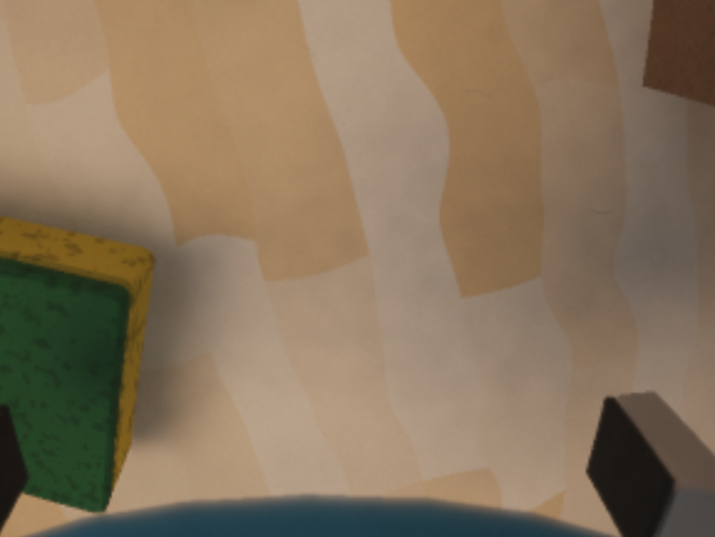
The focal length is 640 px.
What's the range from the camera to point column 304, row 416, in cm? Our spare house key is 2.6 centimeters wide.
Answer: I'd estimate 15.9 centimeters.
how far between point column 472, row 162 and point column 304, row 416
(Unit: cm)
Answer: The distance is about 7.5 centimeters.
